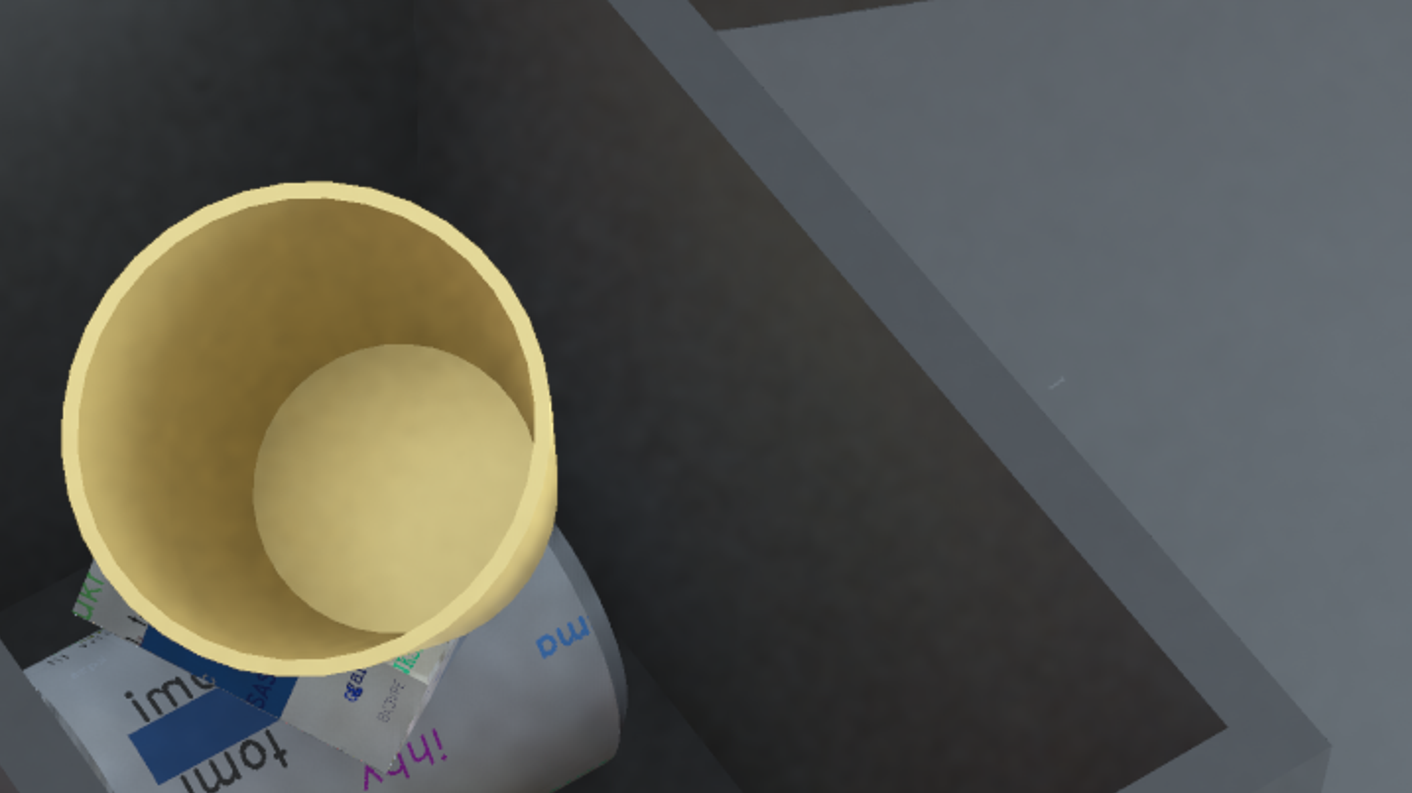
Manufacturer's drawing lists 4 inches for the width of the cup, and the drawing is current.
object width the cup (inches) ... 4
